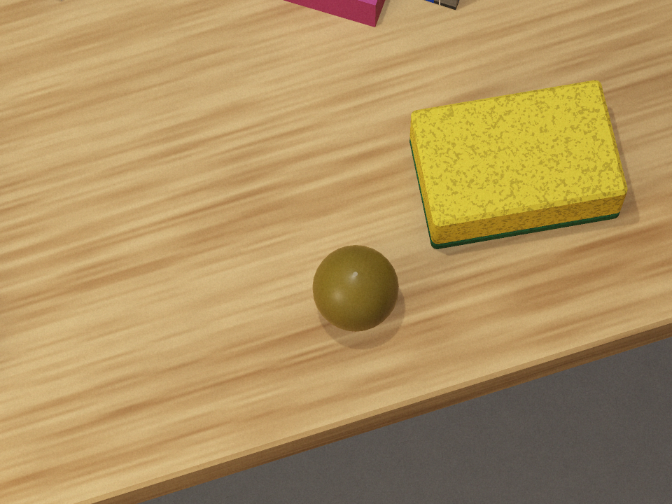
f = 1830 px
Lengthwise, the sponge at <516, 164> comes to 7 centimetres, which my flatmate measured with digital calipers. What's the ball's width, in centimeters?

2.9

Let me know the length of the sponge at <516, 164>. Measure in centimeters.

7

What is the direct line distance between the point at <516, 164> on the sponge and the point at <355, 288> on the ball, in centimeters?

7.3

